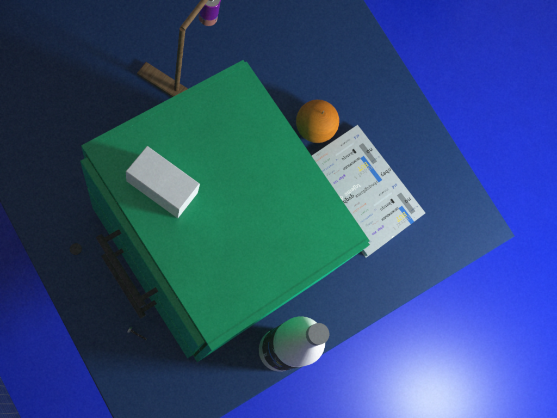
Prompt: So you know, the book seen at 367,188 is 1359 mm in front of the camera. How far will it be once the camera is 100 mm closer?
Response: 1259 mm

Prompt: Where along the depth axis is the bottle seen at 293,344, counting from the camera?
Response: about 1044 mm

